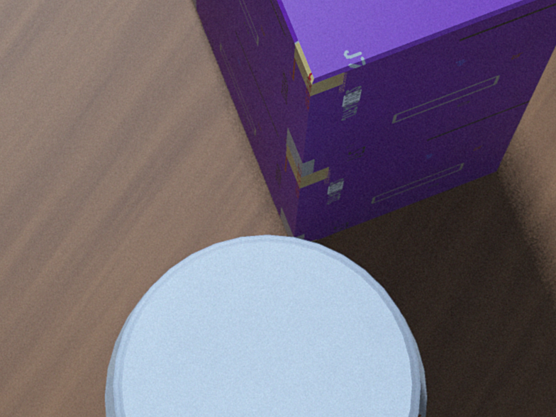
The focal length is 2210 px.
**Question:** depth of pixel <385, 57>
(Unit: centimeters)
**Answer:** 45

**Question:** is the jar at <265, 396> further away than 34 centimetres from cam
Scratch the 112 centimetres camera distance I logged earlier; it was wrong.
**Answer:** yes

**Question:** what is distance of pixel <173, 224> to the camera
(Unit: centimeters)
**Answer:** 60

